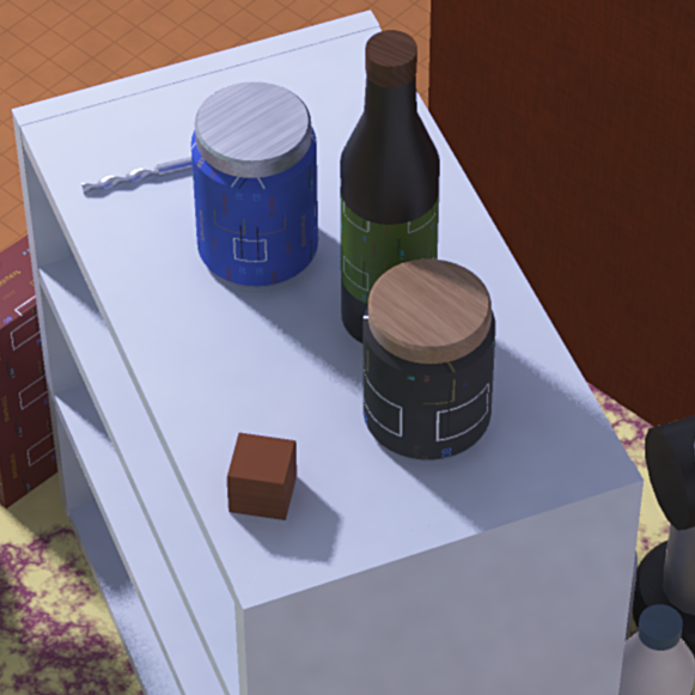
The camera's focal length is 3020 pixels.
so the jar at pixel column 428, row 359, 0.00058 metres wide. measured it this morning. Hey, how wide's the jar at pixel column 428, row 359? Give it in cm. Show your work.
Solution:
0.00058 metres can't be right, so I'll go by the picture.
Depth ≈ 178.4 cm
Endpoints: (363, 358), (493, 358)
Span in pixels = 493 − 363 = 130 px
Physical span = depth × span in pixels / focal length = 178.4 × 130 / 3020 = 7.7 cm
